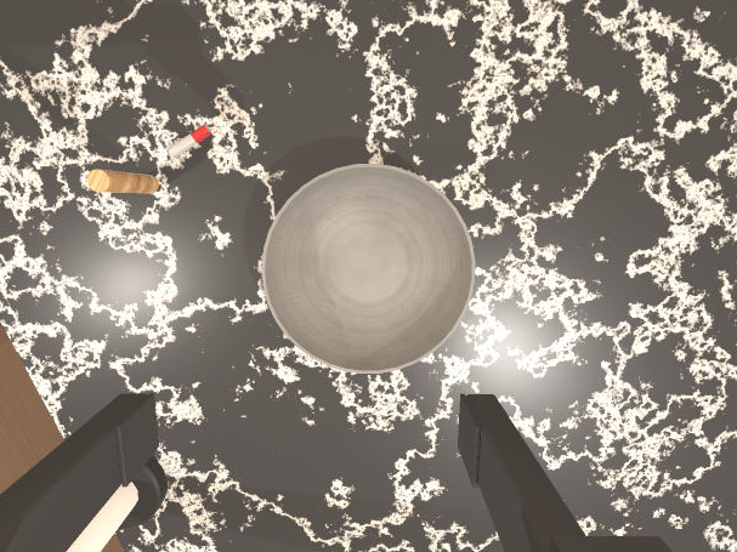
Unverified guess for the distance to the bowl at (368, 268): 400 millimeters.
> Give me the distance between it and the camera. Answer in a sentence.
The bowl at (368, 268) has a depth from the camera of 440 millimeters.
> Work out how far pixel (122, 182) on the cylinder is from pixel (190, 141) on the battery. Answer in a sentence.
The distance from pixel (122, 182) on the cylinder to pixel (190, 141) on the battery is 79 millimeters.
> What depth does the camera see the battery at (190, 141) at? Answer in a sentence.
The camera depth at the battery at (190, 141) is 411 millimeters.
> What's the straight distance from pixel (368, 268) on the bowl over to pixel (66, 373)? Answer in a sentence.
Measured point to point, pixel (368, 268) on the bowl and pixel (66, 373) are 347 millimeters apart.
